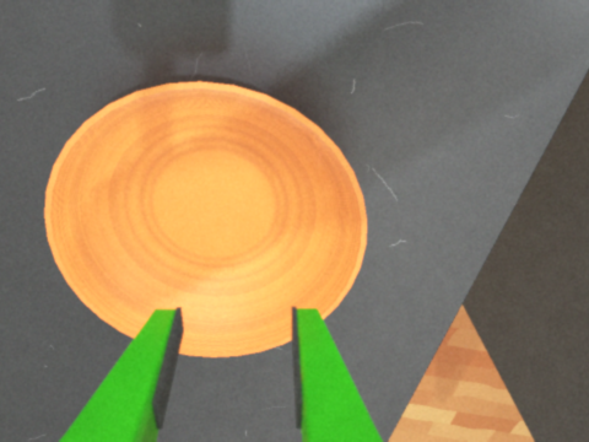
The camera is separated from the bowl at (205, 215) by 311 mm.
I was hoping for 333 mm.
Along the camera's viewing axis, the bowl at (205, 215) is 311 mm out.
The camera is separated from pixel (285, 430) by 425 mm.
